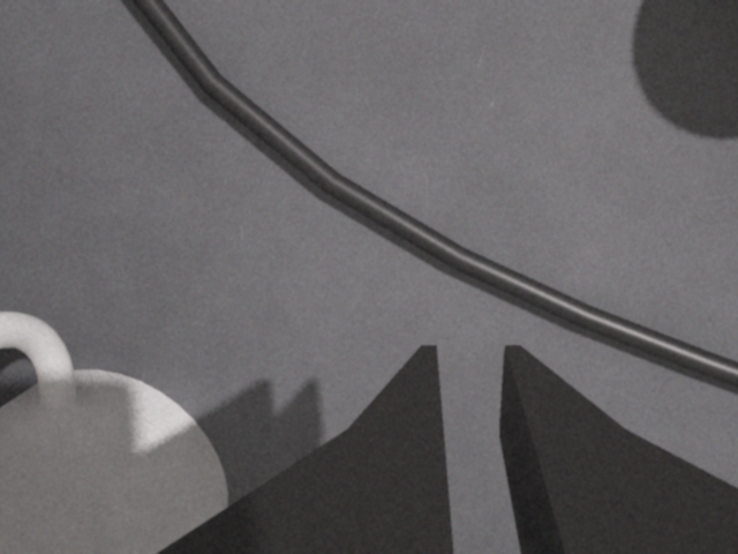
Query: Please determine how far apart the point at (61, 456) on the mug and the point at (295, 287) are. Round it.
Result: 8 centimetres
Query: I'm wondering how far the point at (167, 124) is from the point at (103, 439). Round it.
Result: 9 centimetres
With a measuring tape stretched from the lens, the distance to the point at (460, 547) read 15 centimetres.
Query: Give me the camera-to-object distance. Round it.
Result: 15 centimetres
